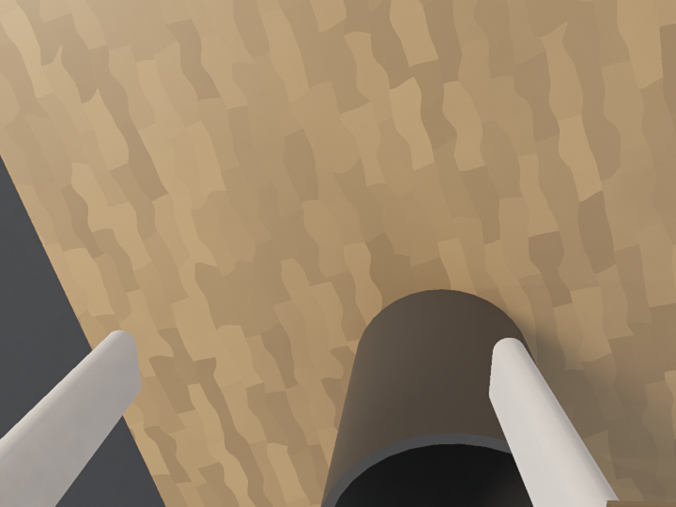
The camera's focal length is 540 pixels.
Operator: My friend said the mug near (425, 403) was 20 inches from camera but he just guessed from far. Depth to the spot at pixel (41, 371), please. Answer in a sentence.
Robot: The camera is 52 inches from the spot at pixel (41, 371).
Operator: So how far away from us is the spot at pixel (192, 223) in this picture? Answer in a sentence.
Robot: The depth is 9 inches.
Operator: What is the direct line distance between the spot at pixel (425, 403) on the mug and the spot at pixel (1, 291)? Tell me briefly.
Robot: Just about 54 inches.
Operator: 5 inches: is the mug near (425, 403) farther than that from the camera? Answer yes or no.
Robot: yes
